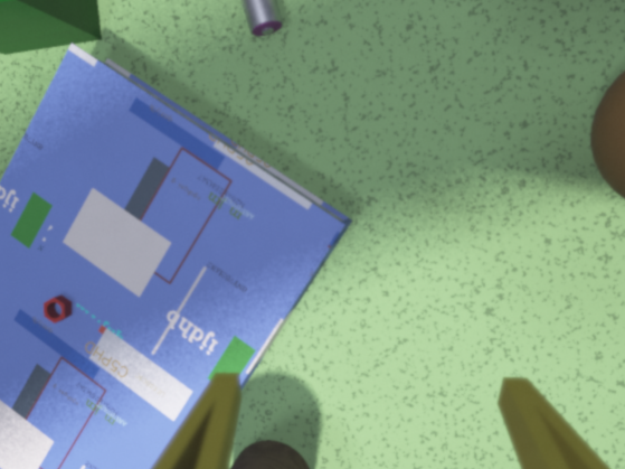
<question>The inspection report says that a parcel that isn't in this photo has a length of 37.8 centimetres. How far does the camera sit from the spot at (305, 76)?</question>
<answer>21.5 centimetres</answer>
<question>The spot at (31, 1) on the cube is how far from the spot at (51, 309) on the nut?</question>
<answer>12.2 centimetres</answer>
